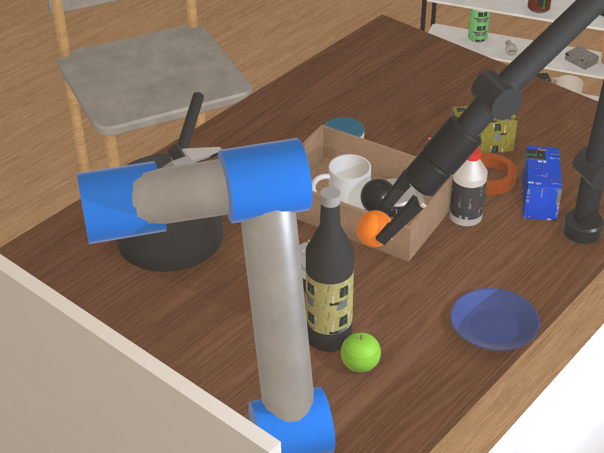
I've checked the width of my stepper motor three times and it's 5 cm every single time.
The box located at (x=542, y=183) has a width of 7 cm.
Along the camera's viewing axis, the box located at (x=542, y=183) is 205 cm out.
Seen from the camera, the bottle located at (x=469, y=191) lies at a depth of 202 cm.
